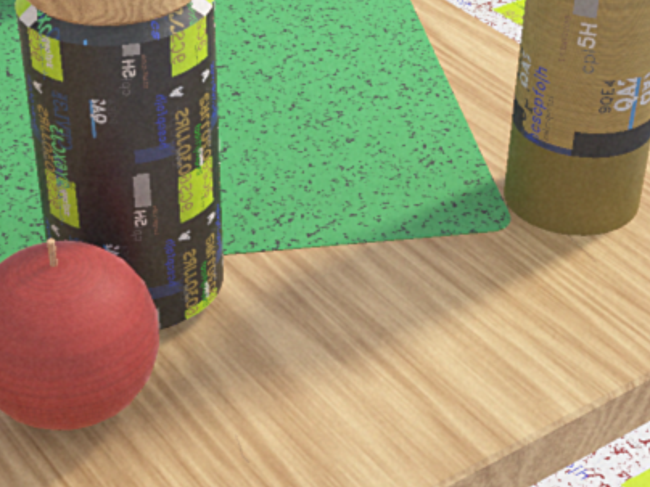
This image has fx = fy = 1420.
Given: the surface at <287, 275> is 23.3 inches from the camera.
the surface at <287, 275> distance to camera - 23.3 inches
